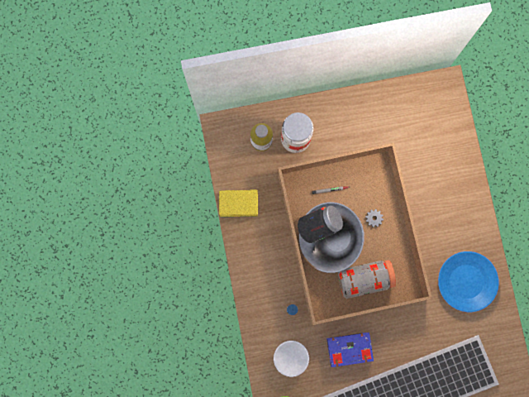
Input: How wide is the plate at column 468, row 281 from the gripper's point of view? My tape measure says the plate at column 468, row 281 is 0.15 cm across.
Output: 0.15 cm can't be right. It looks like about 0.15 meters.
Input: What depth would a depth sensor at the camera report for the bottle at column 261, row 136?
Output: 2.1 meters from the camera.
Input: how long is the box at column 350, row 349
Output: Looks like 0.11 meters.
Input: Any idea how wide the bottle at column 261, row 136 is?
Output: roughly 0.05 meters
